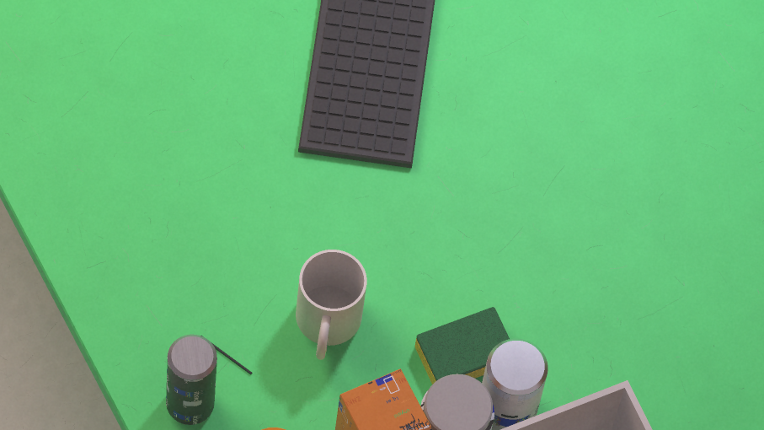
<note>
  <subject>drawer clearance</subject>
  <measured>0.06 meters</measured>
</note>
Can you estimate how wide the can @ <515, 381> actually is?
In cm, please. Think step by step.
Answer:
Distance ~ 407.7 cm
Endpoints: (482, 378), (542, 393)
Span in the image = sqrt((542 - 482)**2 + (393 - 378)**2) = 62 px
Focal length ~ 3810 px
Physical span = distance * span in the image / focal length = 407.7 * 62 / 3810 = 6.6 cm
